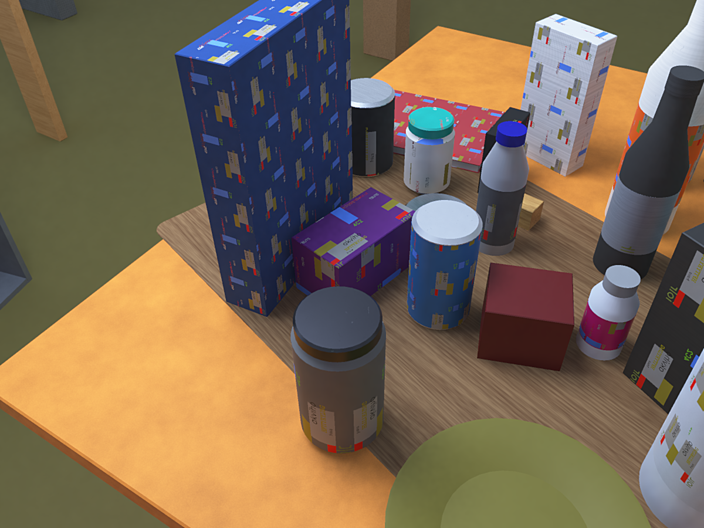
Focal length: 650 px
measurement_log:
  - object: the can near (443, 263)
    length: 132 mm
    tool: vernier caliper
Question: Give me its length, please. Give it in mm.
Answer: 132 mm.

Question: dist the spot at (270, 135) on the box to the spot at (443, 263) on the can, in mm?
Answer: Around 195 mm.

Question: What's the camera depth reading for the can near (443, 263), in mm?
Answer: Around 601 mm.

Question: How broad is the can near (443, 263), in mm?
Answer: Around 63 mm.

